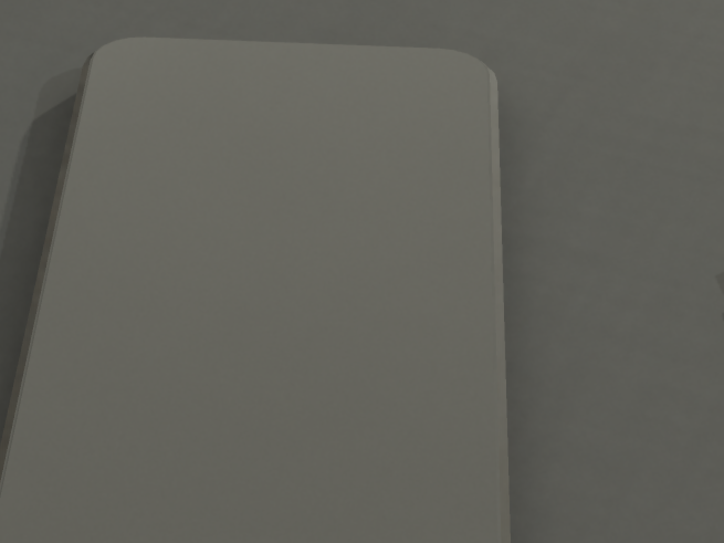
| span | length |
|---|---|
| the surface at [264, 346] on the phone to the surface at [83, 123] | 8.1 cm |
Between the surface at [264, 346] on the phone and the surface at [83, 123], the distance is 8.1 cm.
